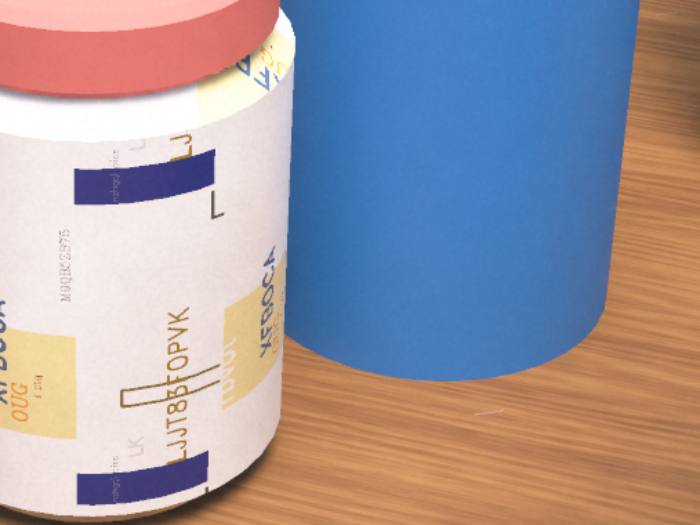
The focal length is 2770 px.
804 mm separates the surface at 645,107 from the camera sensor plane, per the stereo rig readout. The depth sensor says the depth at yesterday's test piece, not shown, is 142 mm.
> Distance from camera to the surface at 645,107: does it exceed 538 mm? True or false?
True
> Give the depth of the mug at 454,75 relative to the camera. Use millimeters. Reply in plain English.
Relative to the camera, the mug at 454,75 sits at a depth of 637 mm.
